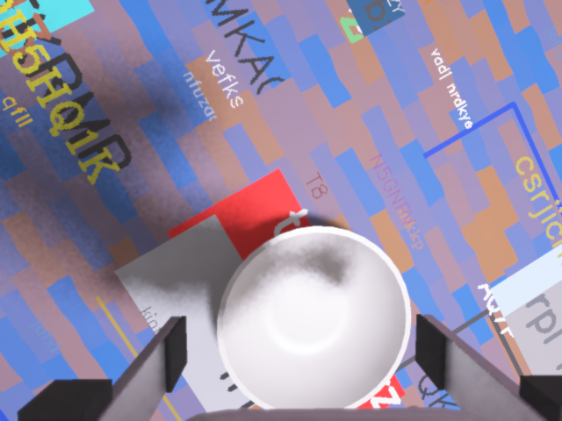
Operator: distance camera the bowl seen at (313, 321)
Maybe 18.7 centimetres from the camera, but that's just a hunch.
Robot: 18.8 centimetres
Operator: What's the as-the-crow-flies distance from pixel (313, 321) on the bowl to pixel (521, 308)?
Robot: 15.3 centimetres
